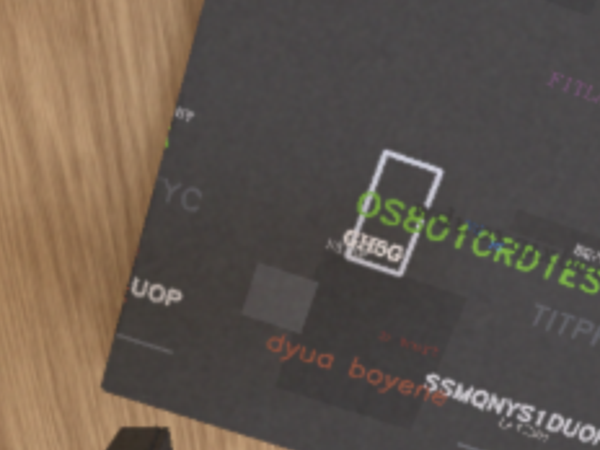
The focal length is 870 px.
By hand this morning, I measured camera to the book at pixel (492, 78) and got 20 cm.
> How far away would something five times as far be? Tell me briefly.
That would be 100 cm.
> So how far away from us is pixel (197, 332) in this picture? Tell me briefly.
That's 24.2 cm.
